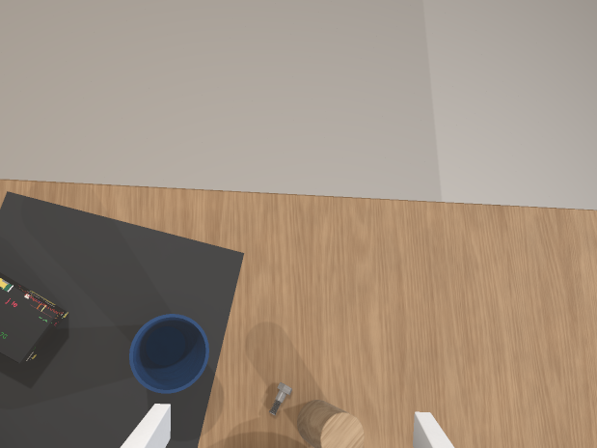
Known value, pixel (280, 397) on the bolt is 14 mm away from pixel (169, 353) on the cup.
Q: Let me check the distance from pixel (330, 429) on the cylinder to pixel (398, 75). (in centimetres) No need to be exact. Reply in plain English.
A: ~138 centimeters
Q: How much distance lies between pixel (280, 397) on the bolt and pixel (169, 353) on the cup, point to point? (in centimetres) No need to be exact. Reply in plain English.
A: That 14 mm doesn't fit this picture. I'd estimate 14 centimeters.
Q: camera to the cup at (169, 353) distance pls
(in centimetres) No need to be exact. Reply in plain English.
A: I'd say 50 centimeters.
